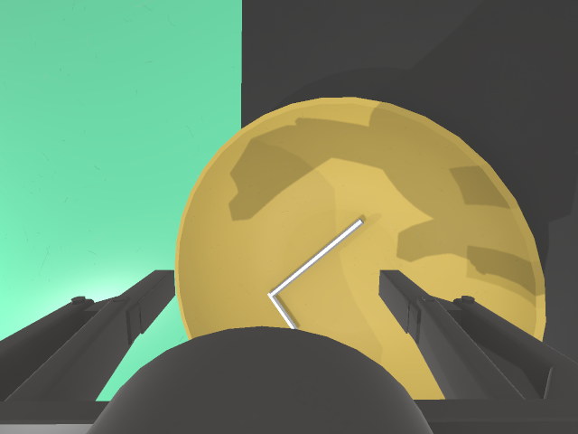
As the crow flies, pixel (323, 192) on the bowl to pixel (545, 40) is 13.5 centimeters.
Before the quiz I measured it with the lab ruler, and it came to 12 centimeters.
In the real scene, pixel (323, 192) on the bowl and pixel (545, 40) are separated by 12 centimeters, point to point.
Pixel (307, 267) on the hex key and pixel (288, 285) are 2 centimeters apart.
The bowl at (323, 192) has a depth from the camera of 18.4 centimeters.
